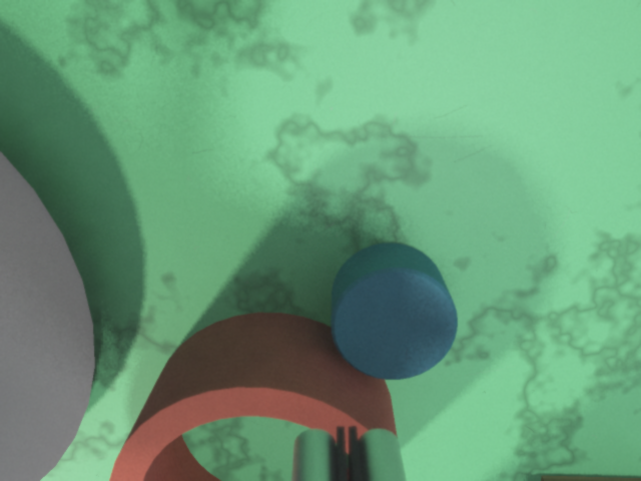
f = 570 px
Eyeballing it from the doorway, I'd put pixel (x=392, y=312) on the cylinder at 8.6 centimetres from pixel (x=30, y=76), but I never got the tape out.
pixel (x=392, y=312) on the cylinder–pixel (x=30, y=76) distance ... 13.9 centimetres
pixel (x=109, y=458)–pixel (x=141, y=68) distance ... 15.8 centimetres
